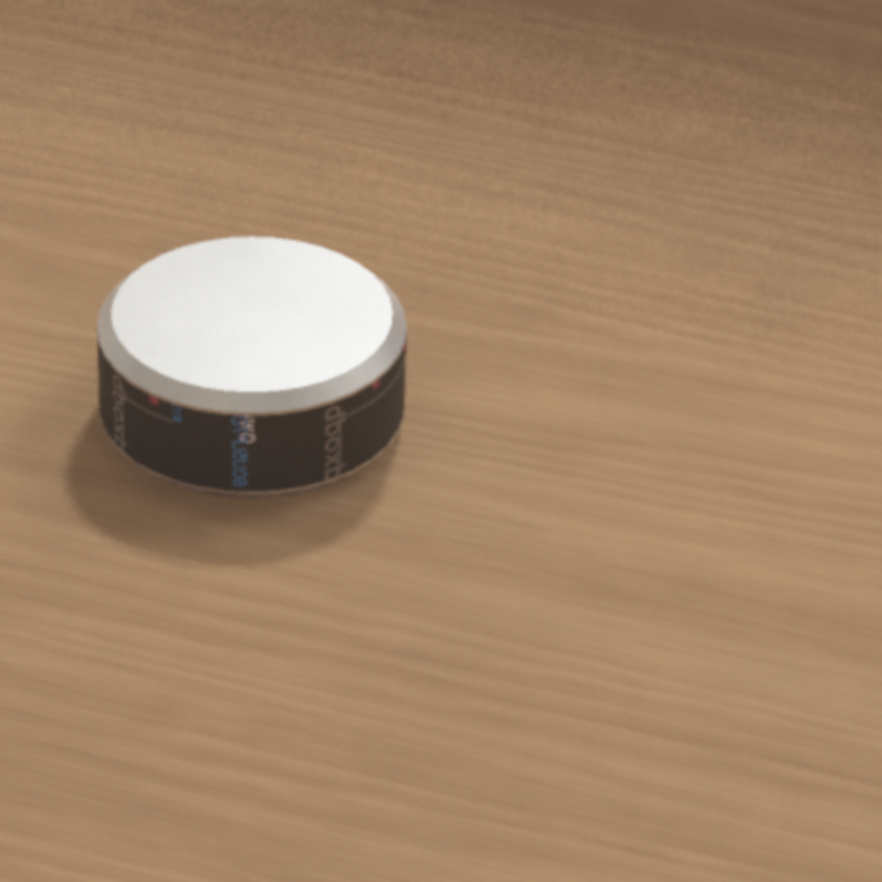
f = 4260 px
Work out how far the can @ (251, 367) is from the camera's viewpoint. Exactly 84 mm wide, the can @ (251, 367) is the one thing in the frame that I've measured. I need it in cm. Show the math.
True size = 8.4 cm, as given
Edges: (98, 367), (405, 367)
Apparent size = 405 - 98 = 307 px
Distance = focal length * true size / apparent size = 4260 * 8.4 / 307 = 116.6 cm
